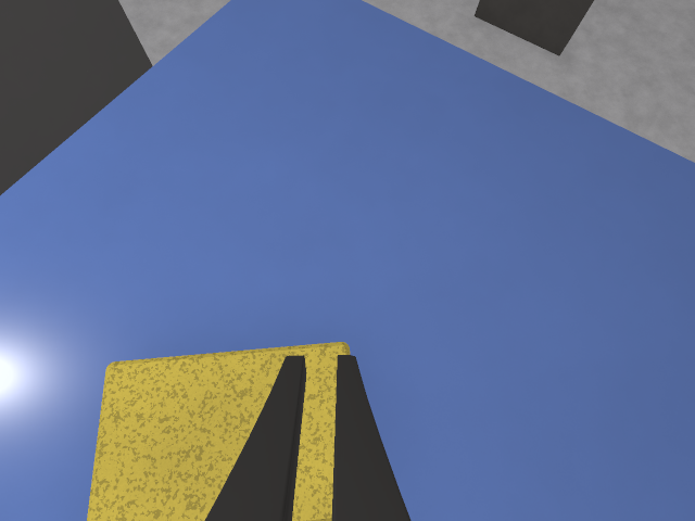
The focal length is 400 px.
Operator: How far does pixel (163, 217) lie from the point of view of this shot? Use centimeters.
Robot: approx. 23.2 cm
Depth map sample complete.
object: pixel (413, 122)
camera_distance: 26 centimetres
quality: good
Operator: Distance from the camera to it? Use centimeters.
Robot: 26 cm
